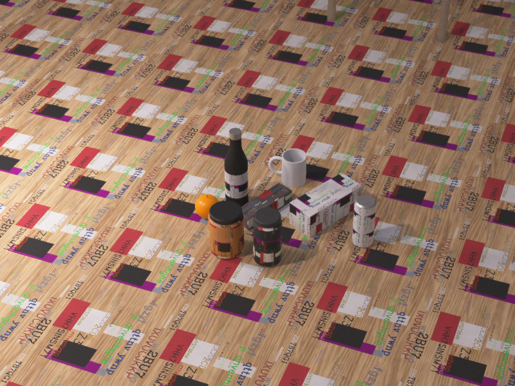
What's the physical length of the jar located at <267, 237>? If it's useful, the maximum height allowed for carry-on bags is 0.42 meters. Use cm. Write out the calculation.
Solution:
Depth ~ 237.4 cm
Edges: (267, 207), (267, 266)
Apparent size = 266 - 207 = 59 px
Focal length ~ 990 px
Real size = depth * apparent size / focal length = 237.4 * 59 / 990 = 14.1 cm
